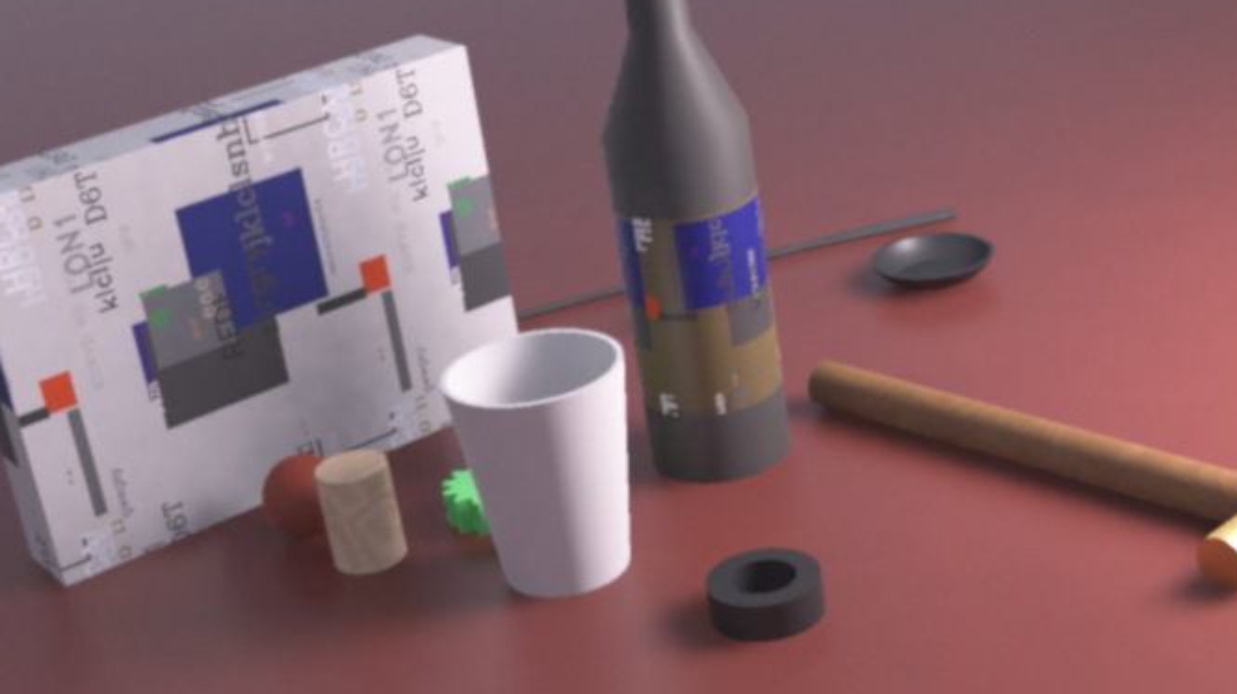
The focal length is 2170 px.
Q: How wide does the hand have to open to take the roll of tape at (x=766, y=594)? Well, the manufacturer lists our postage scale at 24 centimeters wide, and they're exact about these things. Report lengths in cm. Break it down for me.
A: Distance from the camera ~ 99.7 cm
Opposite edges: (708, 604), (821, 586)
Size in pixels = sqrt((821 - 708)**2 + (604 - 586)**2) = 114 px
True size = distance from the camera * size in pixels / focal length = 99.7 * 114 / 2170 = 5.2 cm
